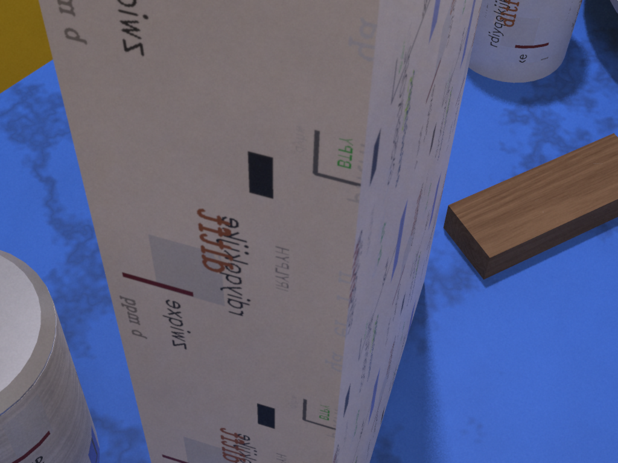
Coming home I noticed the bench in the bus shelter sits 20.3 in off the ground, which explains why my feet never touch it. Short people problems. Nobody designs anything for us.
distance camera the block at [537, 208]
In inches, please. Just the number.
18.9
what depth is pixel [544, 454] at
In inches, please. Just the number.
16.7
